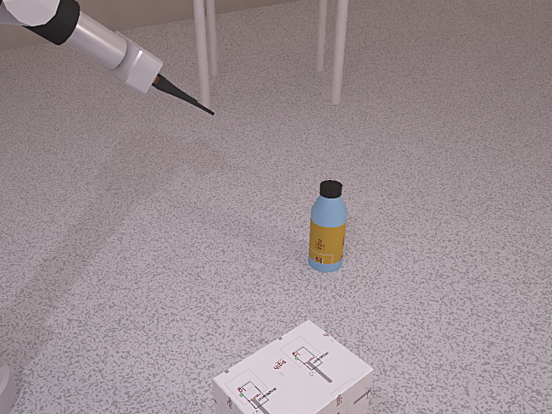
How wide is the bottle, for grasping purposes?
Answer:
4.7 cm
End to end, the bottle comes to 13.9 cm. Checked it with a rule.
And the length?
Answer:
13.9 cm
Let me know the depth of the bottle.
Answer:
65.5 cm
